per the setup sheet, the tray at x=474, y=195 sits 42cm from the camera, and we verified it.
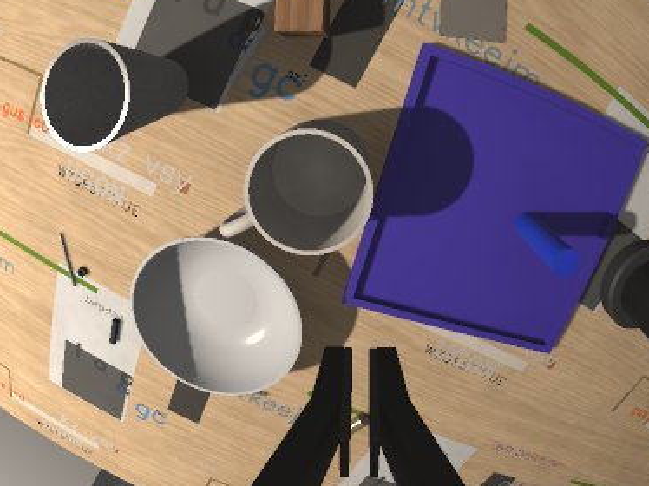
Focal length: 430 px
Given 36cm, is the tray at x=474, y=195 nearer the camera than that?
no
